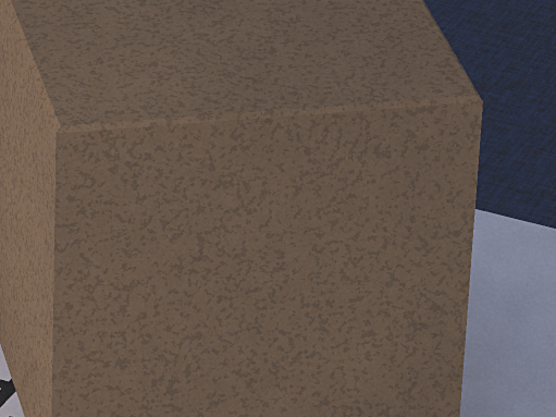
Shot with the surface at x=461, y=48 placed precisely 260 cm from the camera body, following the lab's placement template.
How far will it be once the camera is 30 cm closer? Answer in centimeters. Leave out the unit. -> 230
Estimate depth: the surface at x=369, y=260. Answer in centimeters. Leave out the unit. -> 65.1
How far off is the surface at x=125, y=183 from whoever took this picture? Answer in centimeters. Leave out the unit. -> 63.4
